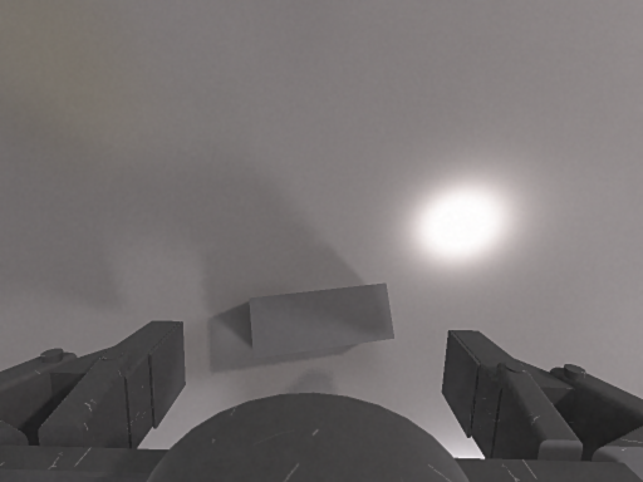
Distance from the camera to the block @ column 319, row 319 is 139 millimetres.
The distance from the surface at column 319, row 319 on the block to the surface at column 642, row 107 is 265 millimetres.
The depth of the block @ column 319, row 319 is 139 millimetres.
